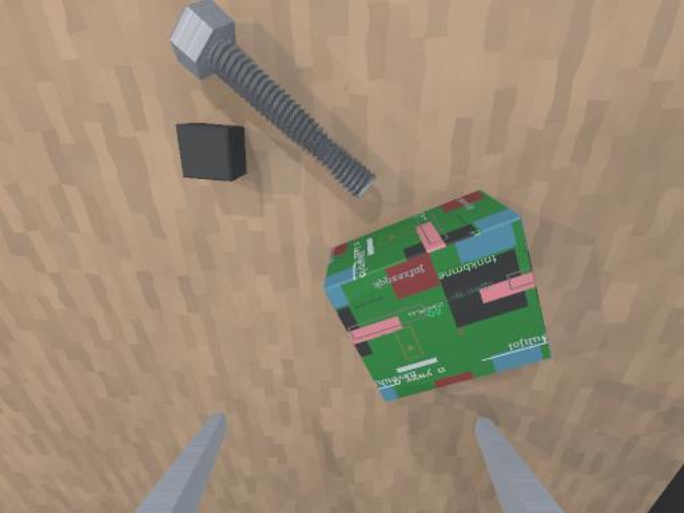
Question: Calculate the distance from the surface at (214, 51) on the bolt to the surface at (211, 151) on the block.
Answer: 0.04 m

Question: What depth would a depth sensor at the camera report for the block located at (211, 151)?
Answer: 0.141 m

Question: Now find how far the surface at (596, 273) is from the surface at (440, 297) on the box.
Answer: 0.117 m

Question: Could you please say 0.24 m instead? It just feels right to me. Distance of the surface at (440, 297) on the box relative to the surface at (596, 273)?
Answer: 0.117 m

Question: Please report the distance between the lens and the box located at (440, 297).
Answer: 0.14 m

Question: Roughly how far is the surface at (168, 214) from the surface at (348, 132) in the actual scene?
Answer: 0.115 m

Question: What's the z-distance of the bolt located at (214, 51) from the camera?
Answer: 0.127 m

